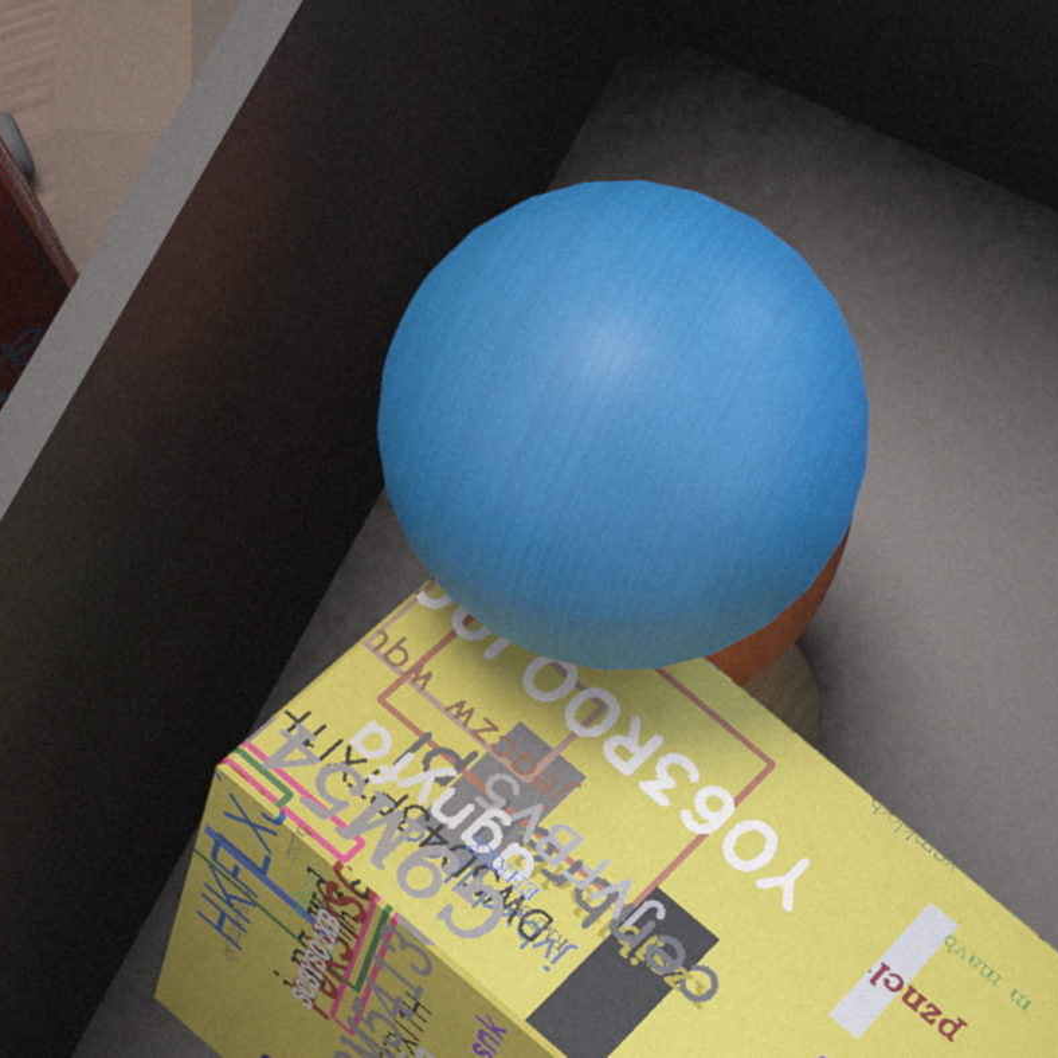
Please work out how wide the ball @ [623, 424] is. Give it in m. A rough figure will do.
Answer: Approx. 0.07 metres.
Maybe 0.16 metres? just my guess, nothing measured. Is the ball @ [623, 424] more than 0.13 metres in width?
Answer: No.
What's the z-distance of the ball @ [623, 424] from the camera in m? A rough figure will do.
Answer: Approx. 0.46 metres.
